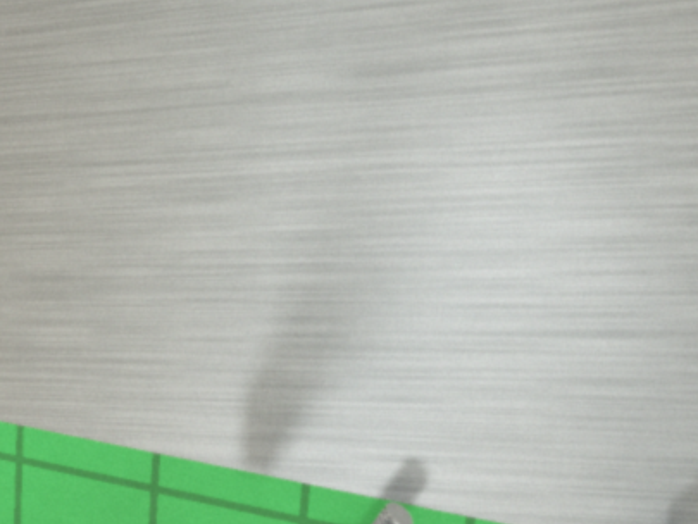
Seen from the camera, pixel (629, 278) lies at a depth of 15 centimeters.
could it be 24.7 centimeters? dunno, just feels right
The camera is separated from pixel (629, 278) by 15 centimeters.
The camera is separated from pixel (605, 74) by 14.4 centimeters.
